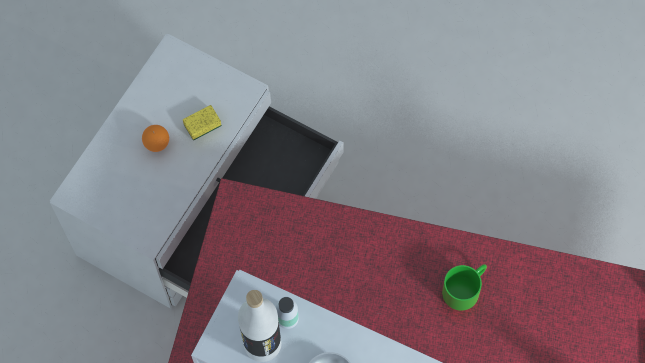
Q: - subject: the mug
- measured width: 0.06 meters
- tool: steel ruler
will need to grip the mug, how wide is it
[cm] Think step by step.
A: True size ~ 6.0 cm (your figure)
Answer: 6.0 cm
